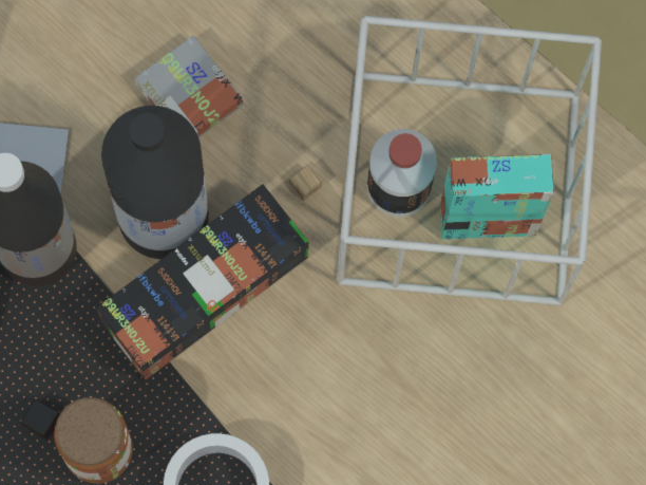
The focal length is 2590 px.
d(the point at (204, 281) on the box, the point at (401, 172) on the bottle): 0.2 m
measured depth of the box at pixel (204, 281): 2.4 m
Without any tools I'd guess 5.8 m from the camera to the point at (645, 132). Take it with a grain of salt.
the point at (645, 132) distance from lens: 3.2 m
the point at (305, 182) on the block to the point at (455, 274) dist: 0.2 m
